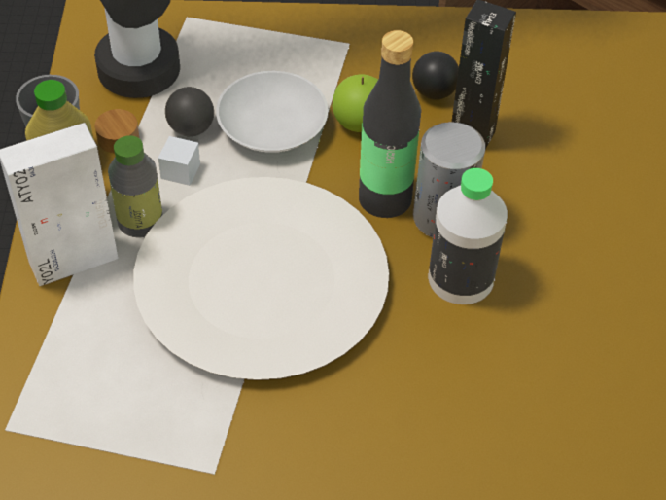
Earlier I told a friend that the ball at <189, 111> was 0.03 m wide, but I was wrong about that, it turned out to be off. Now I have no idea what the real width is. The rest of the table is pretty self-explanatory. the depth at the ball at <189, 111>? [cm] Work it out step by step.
Actual size ≈ 5.4 cm
Opposite edges: (172, 94), (206, 128)
Apparent size = √((206 − 172)² + (128 − 94)²) = 48 px
Focal length ≈ 1240 px
Distance from the camera = focal length × actual size / apparent size = 1240 × 5.4 / 48 = 139.5 cm
